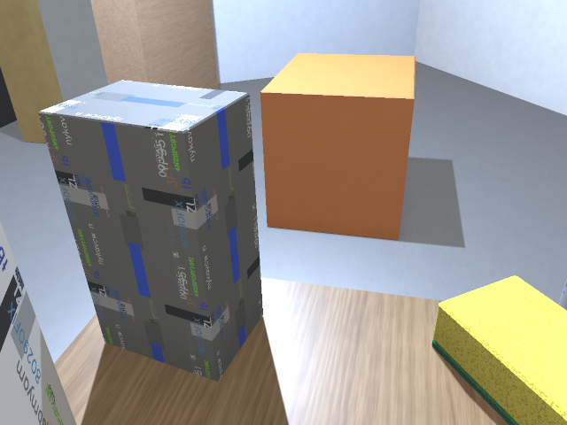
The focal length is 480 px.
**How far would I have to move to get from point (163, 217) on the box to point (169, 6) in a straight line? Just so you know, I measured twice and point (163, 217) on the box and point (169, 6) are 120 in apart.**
120 in.

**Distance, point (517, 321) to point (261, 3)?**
181.3 in.

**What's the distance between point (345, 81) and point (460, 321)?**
73 in.

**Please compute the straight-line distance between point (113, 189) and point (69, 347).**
7.6 in.

